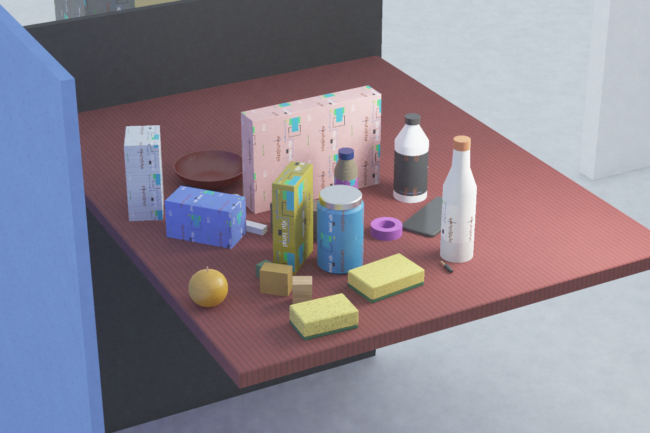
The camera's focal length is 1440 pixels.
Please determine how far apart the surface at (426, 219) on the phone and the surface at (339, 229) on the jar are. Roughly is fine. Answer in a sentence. The distance is about 0.3 m.
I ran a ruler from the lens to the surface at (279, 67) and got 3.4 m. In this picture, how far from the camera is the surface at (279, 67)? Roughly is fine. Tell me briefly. Depth: 3.4 m.
